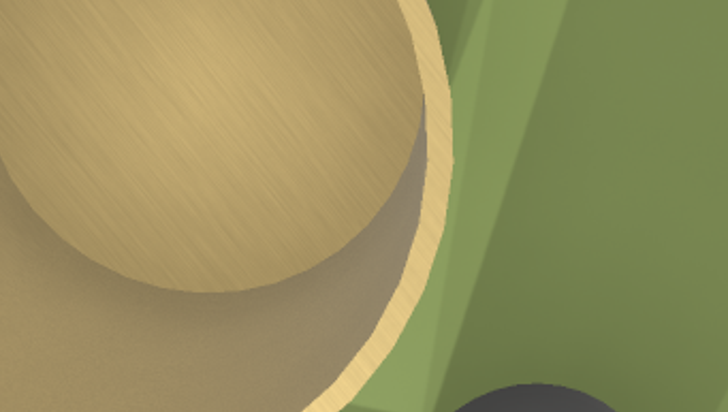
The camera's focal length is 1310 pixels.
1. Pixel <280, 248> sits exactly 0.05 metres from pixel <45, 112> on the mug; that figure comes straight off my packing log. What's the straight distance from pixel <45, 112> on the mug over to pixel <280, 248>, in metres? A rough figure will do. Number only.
0.05
